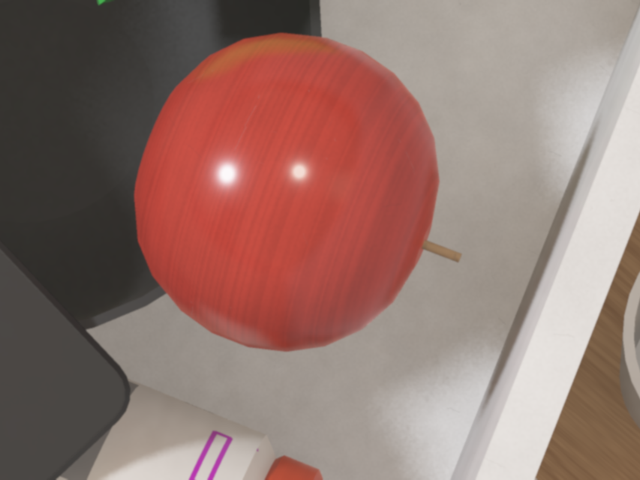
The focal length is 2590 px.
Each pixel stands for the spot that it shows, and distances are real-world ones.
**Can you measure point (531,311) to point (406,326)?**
14.5 cm

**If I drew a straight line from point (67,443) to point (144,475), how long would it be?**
2.7 cm

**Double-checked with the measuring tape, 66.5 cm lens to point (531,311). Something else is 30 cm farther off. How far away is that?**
96.5 cm

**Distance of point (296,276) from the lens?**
64.2 cm

